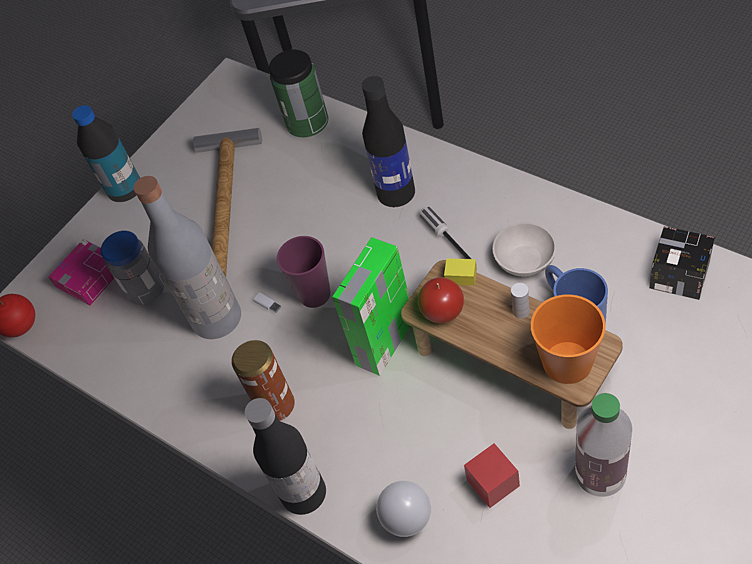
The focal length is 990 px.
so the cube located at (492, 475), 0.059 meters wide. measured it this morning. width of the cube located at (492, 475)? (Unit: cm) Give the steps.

Actual size = 5.9 cm, as given
Answer: 5.9 cm
